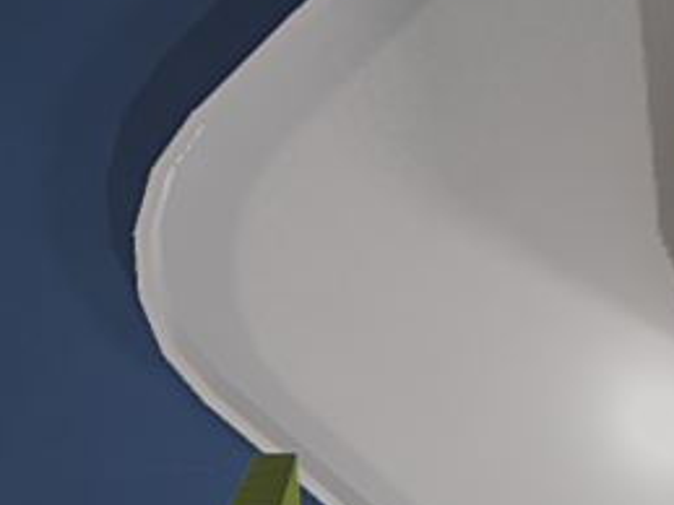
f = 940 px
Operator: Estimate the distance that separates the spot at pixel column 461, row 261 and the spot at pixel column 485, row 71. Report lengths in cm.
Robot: Somewhere around 5.4 centimeters.
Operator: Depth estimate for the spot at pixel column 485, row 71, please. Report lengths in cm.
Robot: I'd estimate 24.9 centimeters.
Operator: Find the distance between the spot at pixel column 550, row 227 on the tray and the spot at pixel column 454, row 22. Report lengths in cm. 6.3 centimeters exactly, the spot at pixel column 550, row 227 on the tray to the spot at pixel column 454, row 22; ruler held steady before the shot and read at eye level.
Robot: According to the information above, 6.3 centimeters.
